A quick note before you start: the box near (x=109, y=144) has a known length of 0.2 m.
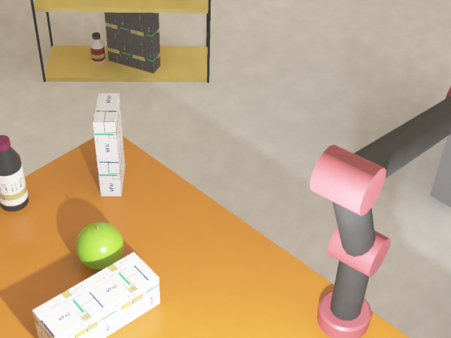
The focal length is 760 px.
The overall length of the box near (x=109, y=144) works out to 0.2 m.
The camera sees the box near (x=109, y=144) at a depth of 1.37 m.
